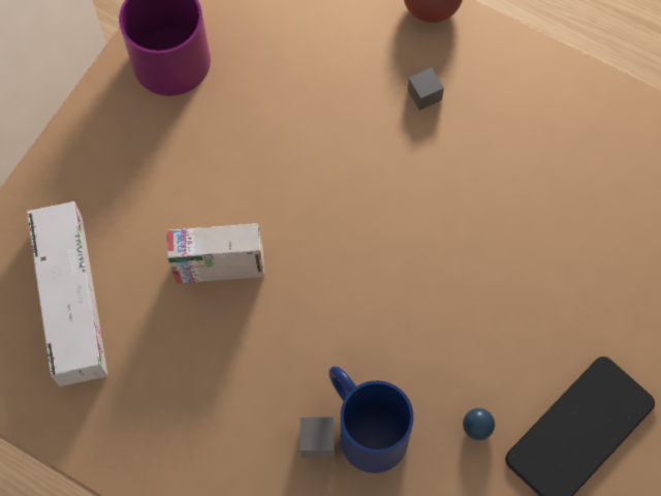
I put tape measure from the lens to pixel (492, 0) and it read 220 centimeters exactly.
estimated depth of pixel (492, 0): 220 centimeters
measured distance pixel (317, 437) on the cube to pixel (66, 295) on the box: 28.5 centimeters
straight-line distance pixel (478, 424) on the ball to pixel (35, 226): 48.3 centimeters
